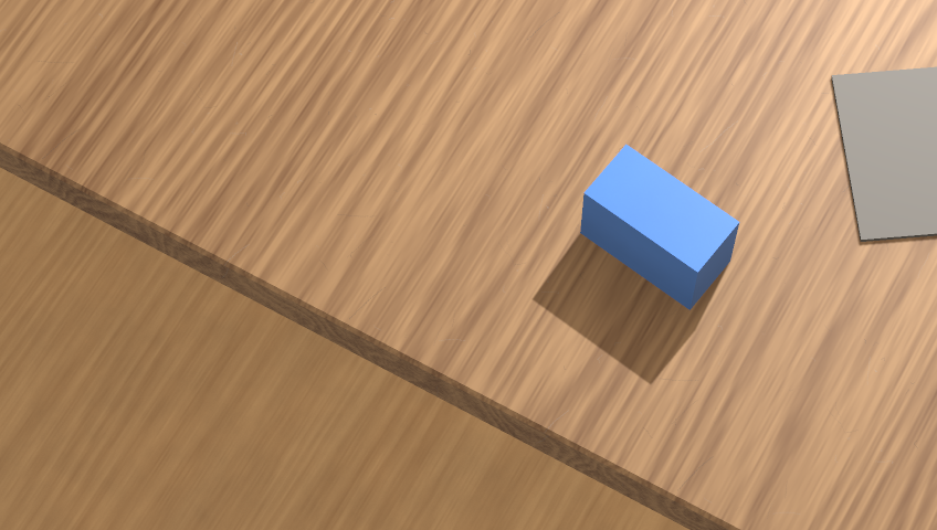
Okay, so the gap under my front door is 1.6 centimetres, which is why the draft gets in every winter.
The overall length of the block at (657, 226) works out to 7.5 centimetres.
